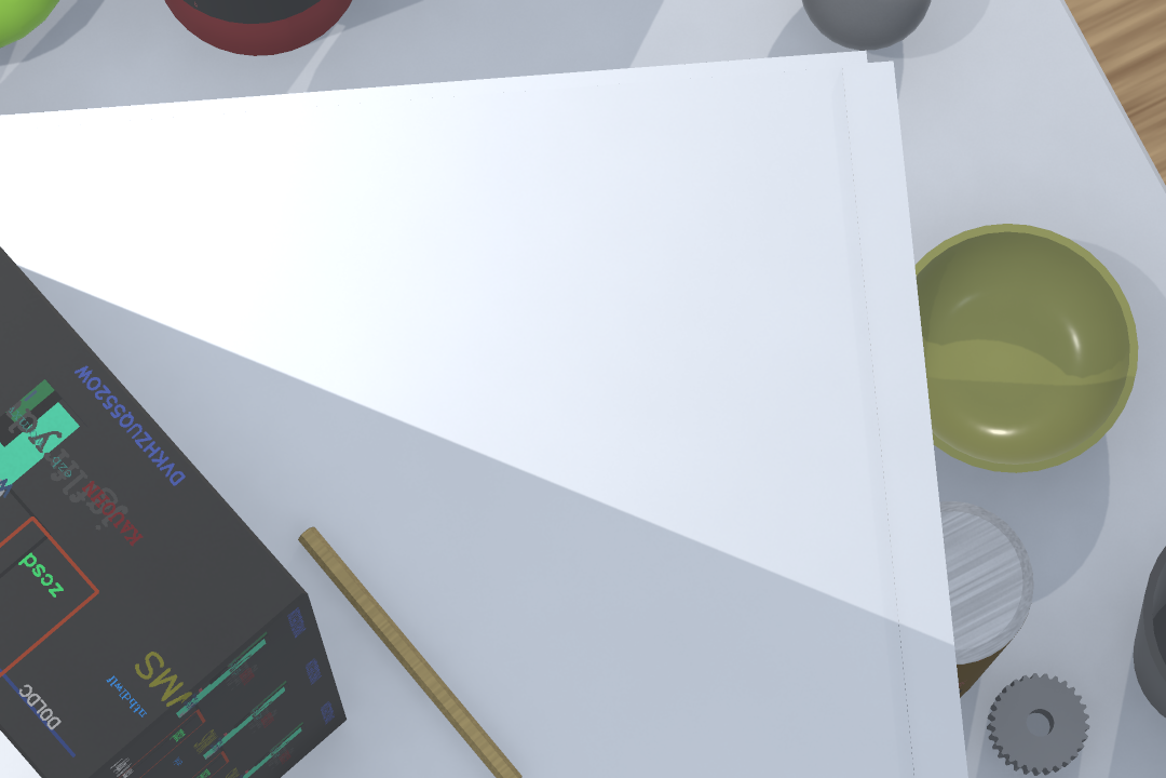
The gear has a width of 0.03 meters.
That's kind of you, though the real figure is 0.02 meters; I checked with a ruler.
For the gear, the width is 0.02 meters.
